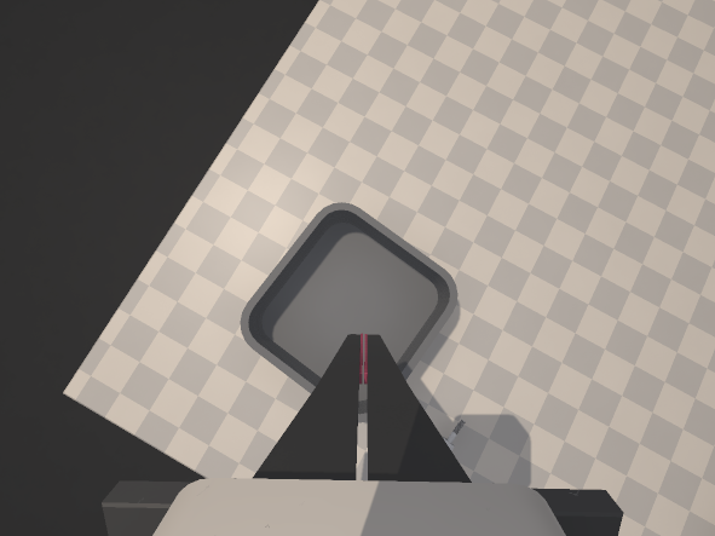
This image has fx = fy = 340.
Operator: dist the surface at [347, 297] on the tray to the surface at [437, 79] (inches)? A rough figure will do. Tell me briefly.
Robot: About 8 inches, straight-line.
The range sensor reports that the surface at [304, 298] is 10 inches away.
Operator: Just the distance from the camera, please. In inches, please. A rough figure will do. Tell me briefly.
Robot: 10 inches from the camera.
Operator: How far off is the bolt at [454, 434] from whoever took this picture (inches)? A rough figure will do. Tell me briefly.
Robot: Depth: 9 inches.
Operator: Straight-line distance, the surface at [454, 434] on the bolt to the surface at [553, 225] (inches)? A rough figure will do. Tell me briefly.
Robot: I get 7 inches.
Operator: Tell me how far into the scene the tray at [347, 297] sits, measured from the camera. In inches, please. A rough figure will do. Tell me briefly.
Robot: The depth is 10 inches.
